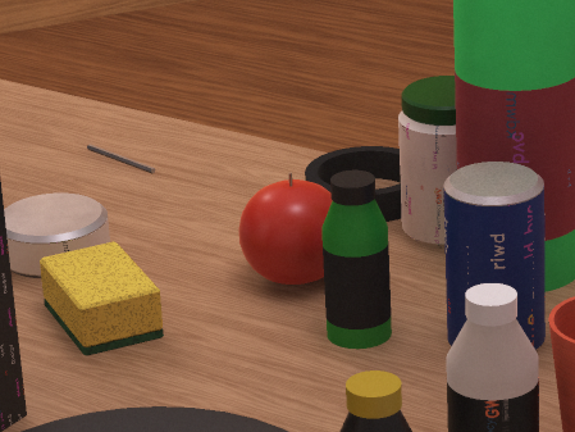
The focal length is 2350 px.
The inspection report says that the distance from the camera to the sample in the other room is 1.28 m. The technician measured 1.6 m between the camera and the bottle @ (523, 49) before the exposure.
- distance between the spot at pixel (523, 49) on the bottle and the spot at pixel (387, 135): 1.99 m.
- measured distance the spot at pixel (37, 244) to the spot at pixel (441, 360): 0.33 m.
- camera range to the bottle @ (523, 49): 1.6 m.
